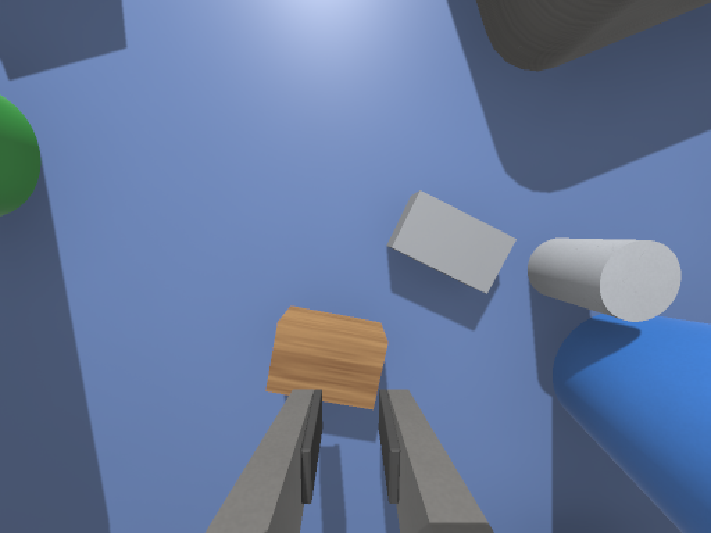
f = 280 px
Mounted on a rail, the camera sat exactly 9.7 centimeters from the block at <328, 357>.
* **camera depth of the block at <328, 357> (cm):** 9.7
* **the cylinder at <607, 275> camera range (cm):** 8.3
